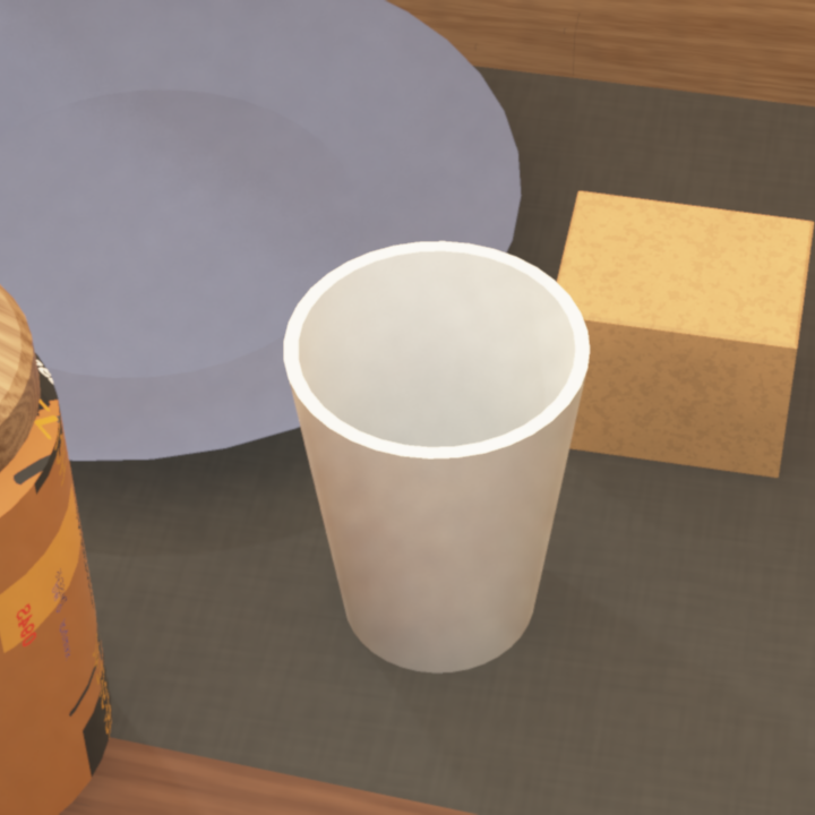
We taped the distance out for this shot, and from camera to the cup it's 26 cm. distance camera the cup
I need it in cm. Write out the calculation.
Depth = 26.0 cm (your figure)
There's nothing to calculate: the depth is 26.0 cm.
